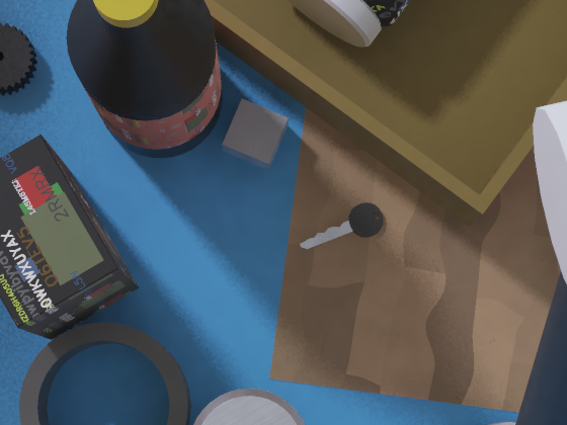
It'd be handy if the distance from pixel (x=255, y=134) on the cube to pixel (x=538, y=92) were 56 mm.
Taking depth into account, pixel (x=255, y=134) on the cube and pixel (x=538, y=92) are 176 mm apart.
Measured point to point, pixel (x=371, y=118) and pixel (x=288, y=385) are 174 mm apart.
